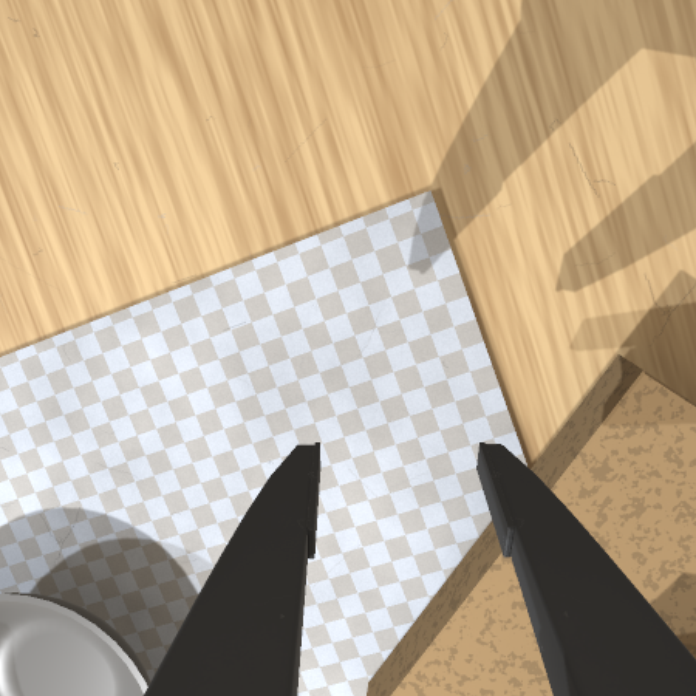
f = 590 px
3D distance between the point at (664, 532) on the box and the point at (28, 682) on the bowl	0.272 metres
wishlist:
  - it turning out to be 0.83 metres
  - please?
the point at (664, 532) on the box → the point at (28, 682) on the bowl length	0.272 metres
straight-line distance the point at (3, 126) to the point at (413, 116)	0.16 metres
